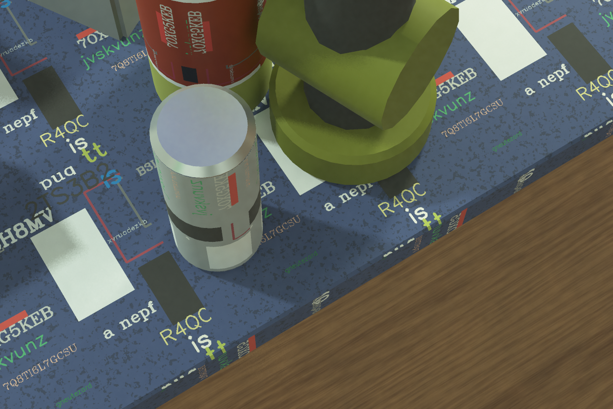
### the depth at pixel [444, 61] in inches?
Around 29.6 in

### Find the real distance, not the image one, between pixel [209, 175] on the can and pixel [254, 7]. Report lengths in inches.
Around 4.7 in

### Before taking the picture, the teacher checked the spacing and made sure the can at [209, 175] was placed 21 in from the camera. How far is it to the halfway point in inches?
10.5 in

